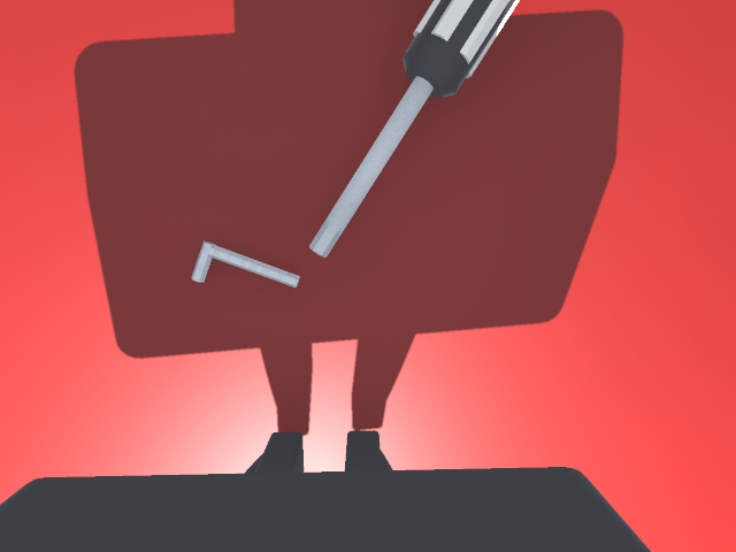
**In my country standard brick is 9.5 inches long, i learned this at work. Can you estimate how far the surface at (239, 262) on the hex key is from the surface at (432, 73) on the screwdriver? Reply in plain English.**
I'd say 3.4 inches.

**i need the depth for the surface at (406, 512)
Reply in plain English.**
3.5 inches.

